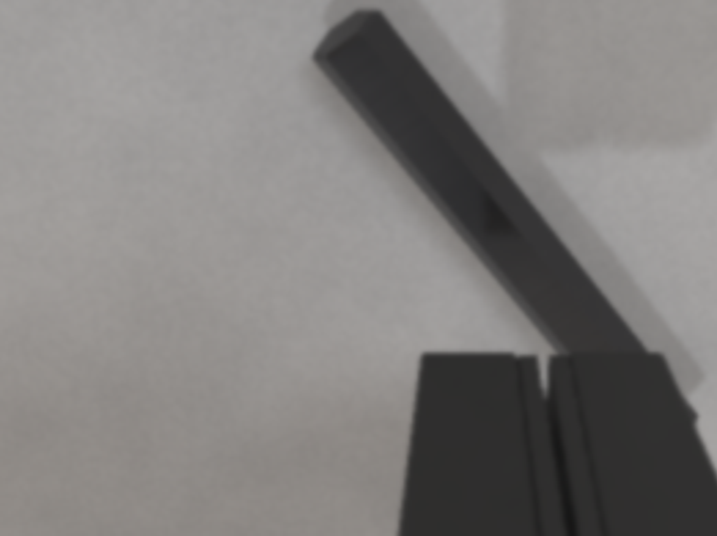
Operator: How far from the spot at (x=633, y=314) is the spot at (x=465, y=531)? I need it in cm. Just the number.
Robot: 5.9
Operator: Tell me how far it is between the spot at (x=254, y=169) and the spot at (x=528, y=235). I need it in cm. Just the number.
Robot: 2.8
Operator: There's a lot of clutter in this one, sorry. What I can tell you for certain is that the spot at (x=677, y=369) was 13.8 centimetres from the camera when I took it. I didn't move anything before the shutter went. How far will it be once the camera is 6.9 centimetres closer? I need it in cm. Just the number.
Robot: 6.9
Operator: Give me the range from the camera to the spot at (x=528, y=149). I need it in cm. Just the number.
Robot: 12.4
